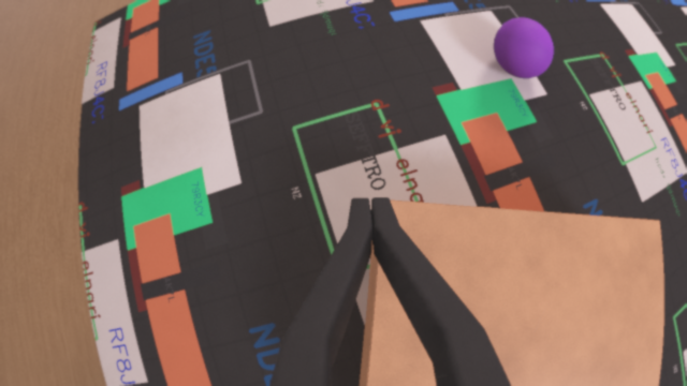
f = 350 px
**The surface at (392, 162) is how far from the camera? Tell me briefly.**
The camera is separated from the surface at (392, 162) by 310 millimeters.

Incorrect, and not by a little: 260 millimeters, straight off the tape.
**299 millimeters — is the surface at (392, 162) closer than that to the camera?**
Yes.

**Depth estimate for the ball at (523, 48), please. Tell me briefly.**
Measured from the camera, the ball at (523, 48) is 239 millimeters away.

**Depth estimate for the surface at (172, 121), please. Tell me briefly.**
The distance between the lens and the surface at (172, 121) is 277 millimeters.

